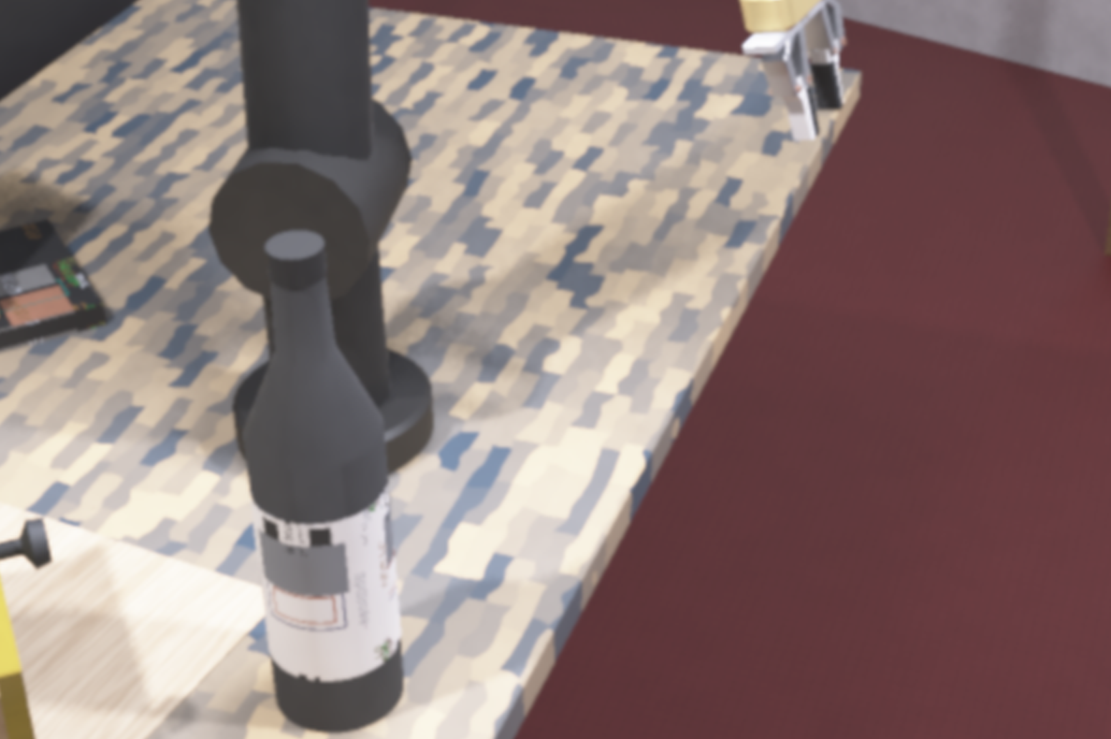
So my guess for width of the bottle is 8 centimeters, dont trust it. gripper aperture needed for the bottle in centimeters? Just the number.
7.5
